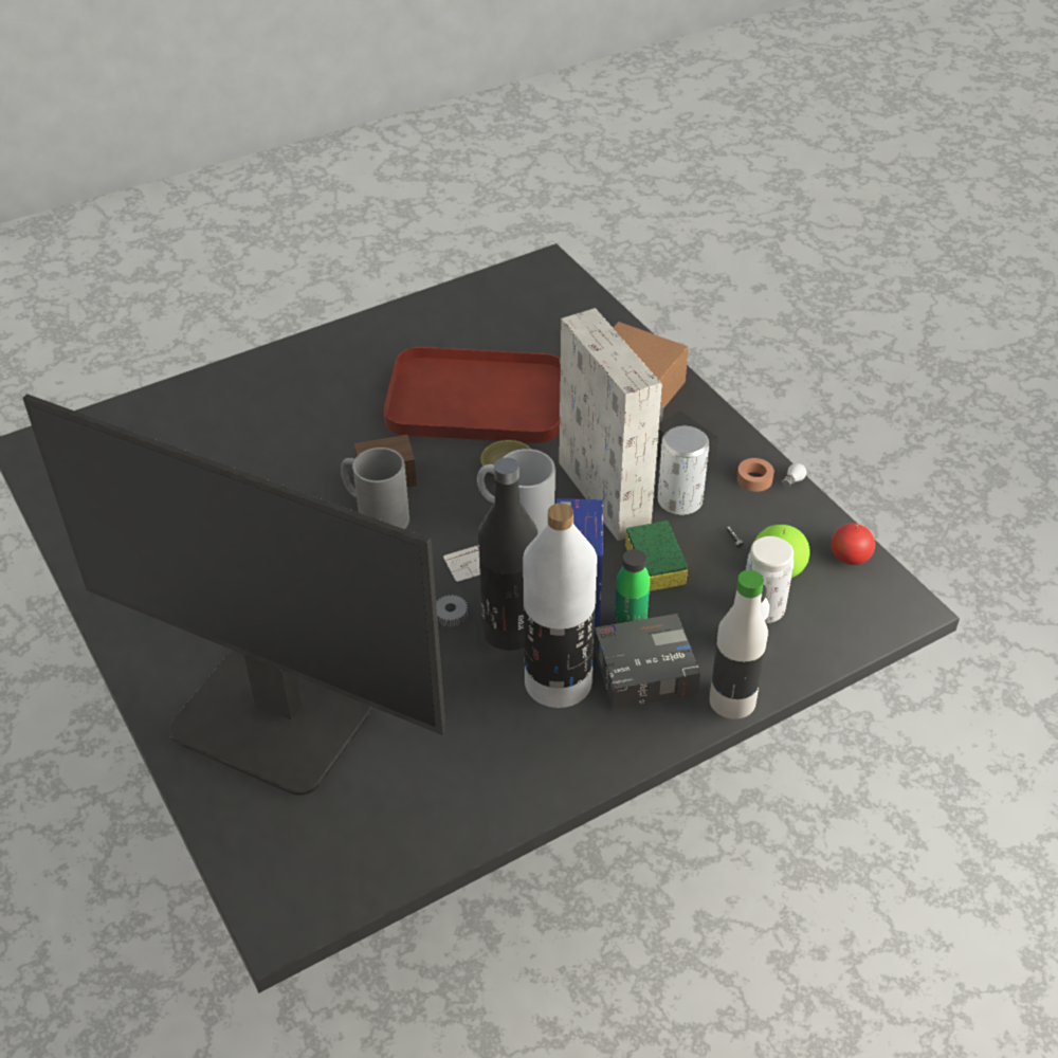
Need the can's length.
0.13m.
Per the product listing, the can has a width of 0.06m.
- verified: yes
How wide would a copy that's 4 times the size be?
0.24m.
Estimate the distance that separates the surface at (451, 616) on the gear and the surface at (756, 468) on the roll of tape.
0.51m.
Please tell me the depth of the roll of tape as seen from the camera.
2.06m.
